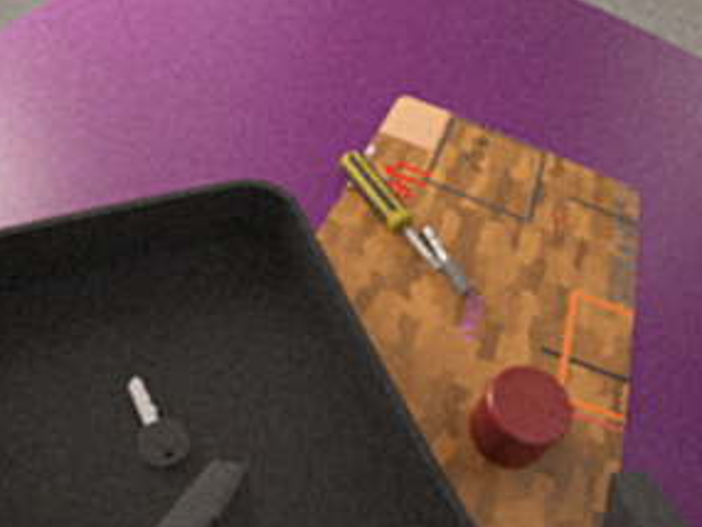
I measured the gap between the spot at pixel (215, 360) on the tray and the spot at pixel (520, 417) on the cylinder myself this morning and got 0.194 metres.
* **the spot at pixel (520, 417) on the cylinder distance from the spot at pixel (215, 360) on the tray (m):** 0.194
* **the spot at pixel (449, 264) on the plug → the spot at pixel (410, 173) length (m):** 0.114
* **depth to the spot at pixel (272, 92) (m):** 0.589
